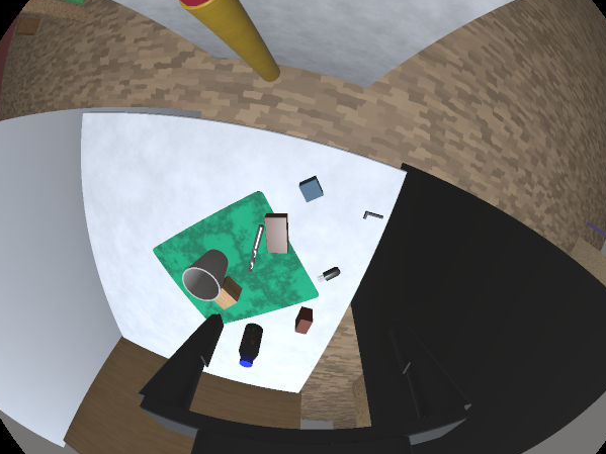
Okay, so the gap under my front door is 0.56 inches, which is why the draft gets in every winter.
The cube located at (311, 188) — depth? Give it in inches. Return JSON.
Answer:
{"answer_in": 13.5}
